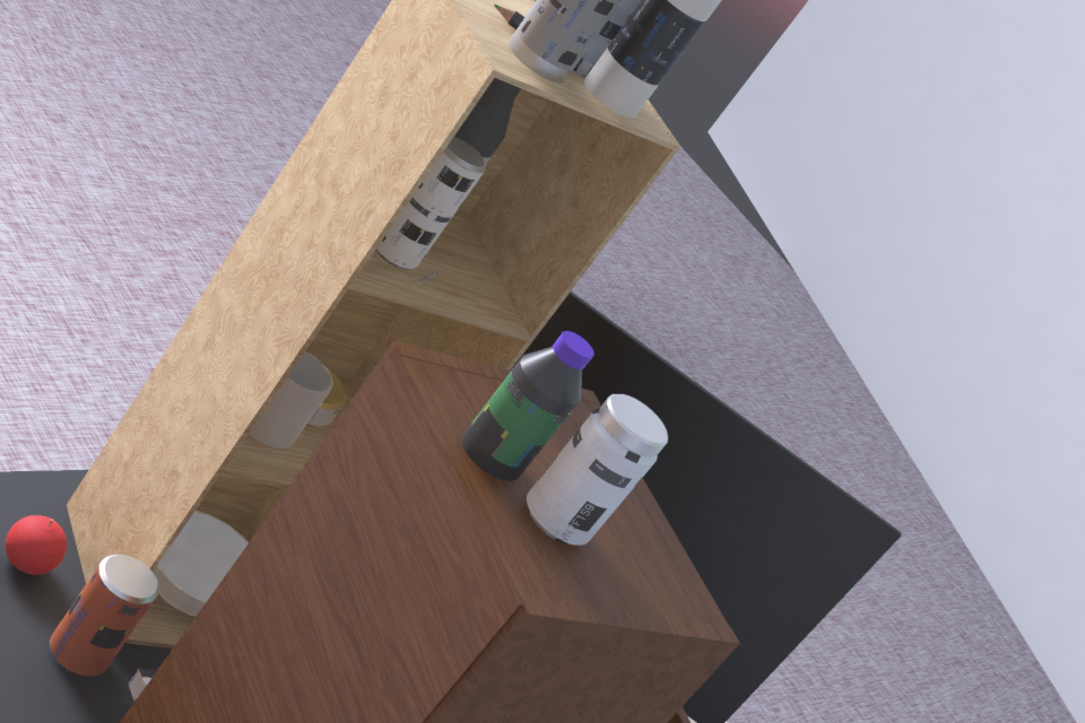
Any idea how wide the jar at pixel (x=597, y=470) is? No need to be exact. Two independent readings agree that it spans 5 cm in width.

5 cm

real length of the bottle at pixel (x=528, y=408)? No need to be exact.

11 cm

